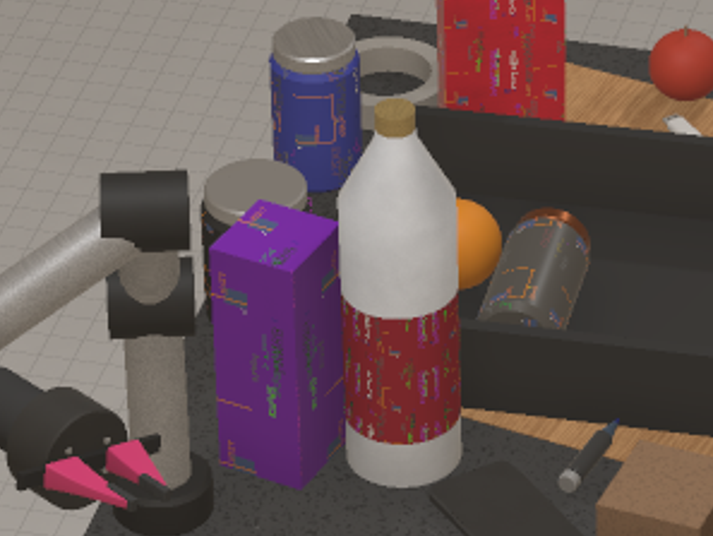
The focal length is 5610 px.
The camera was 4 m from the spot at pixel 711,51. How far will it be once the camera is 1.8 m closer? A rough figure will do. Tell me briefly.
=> It works out to 2.2 m.
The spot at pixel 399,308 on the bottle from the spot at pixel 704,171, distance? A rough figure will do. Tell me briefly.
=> It comes to 0.4 m.
